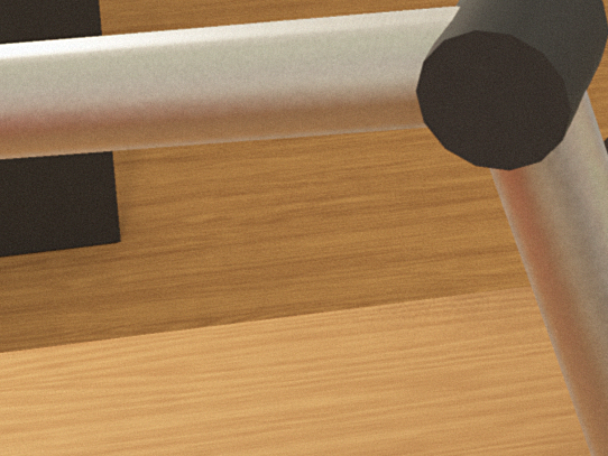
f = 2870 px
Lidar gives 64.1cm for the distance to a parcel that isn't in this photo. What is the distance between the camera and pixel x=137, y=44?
104.6cm
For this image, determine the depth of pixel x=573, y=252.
103.2cm
